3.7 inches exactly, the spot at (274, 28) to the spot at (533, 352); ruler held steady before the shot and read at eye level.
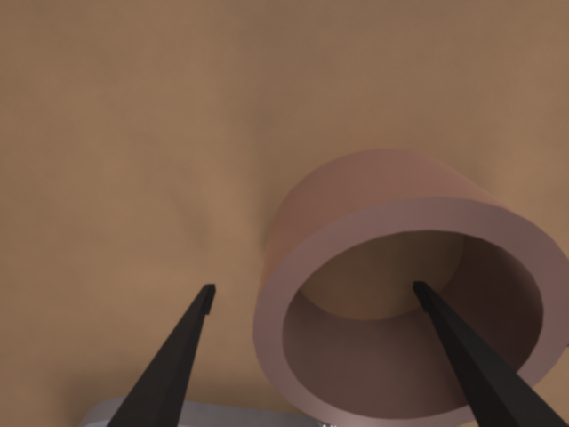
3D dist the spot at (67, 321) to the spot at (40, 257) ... 1.1 inches
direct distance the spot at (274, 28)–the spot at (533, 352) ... 3.7 inches
